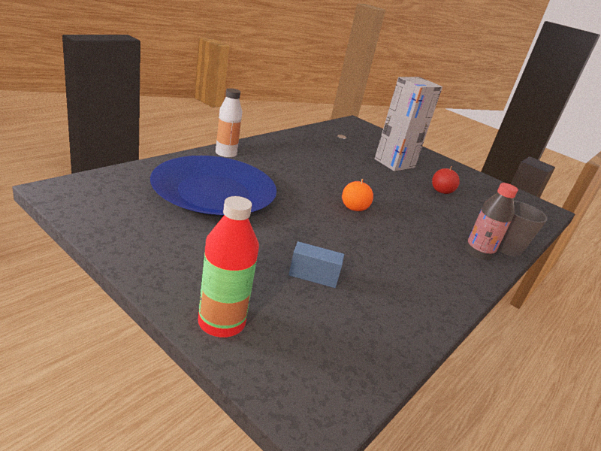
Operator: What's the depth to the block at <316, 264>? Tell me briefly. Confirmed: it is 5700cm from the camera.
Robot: 5700cm can't be right. It looks like about 70.3cm.
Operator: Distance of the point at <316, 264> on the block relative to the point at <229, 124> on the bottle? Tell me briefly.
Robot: It's about 44cm.
